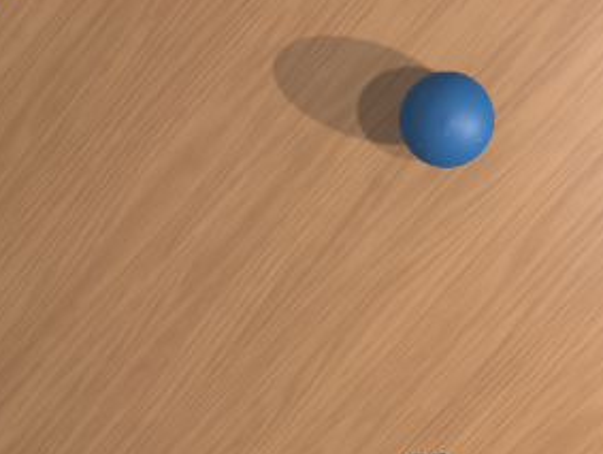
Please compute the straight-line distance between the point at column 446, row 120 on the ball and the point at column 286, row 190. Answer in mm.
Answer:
My estimate is 88 mm.
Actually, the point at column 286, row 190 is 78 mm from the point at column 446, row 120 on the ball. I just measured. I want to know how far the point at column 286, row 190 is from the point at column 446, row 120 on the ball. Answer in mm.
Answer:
According to the information above, 78 mm.
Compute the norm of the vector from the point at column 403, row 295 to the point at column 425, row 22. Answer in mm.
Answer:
Straight line: 107 mm.
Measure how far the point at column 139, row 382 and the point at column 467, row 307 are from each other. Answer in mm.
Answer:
I get 140 mm.
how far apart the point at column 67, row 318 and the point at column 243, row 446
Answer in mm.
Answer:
It comes to 90 mm.
